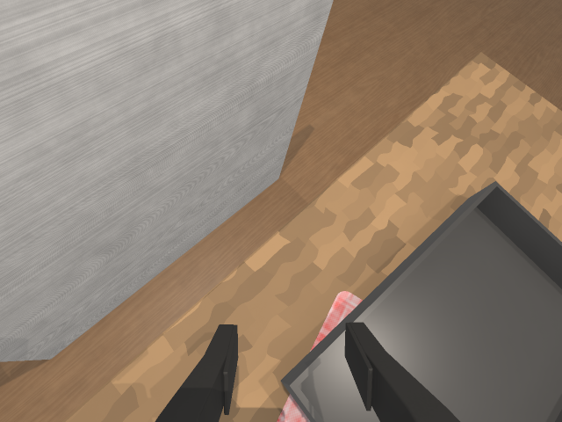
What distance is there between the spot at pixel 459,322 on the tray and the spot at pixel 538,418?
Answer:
10.1 centimetres
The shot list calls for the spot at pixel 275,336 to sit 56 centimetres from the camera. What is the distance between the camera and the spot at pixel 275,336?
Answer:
28.1 centimetres
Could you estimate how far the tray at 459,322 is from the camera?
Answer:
31 centimetres
